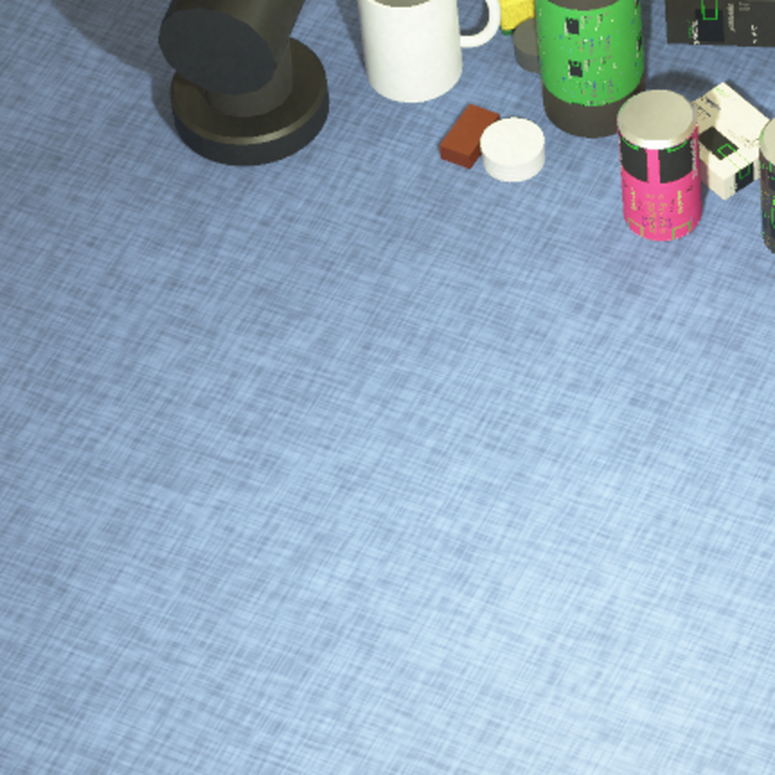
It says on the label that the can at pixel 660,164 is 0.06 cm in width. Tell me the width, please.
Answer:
0.06 cm can't be right. It looks like about 0.06 meters.
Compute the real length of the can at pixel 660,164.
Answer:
0.13 meters
